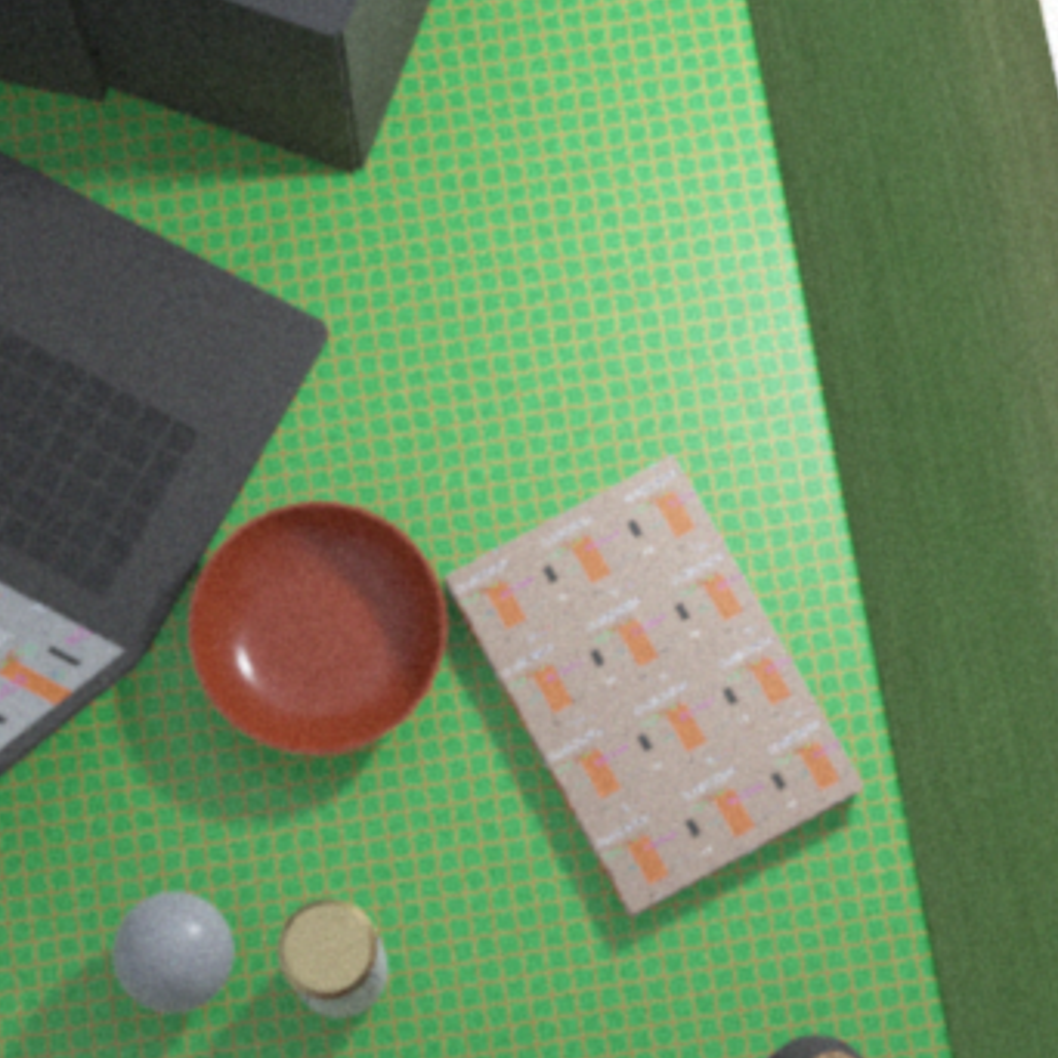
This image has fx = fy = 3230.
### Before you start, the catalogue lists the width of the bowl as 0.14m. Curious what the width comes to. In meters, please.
0.14m

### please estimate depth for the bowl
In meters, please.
1.8m

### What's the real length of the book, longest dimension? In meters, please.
0.21m

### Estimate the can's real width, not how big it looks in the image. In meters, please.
0.05m

